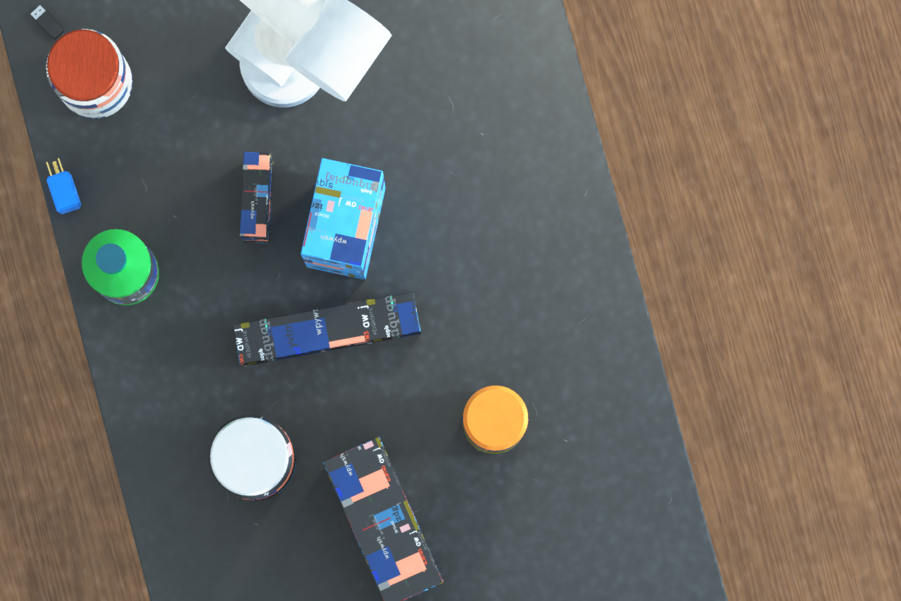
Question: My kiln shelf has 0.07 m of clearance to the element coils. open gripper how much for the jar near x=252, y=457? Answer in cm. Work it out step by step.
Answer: Distance from the camera ≈ 343.8 cm
Endpoints: (220, 427), (282, 489)
Apparent size = √((282 − 220)² + (489 − 427)²) = 88 px
Focal length ≈ 3370 px
Real size = distance from the camera × apparent size ÷ focal length = 343.8 × 88 ÷ 3370 = 9.0 cm
